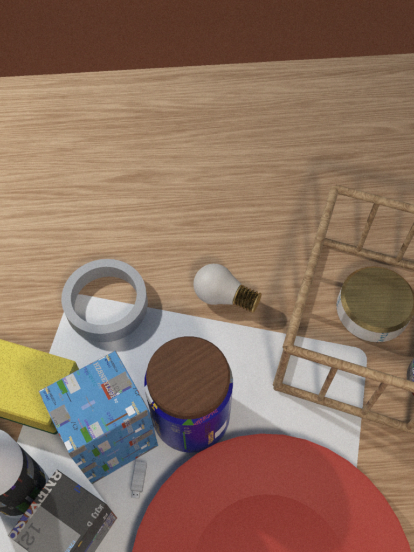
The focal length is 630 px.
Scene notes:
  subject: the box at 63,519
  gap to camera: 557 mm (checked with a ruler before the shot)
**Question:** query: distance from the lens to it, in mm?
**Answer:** 557 mm

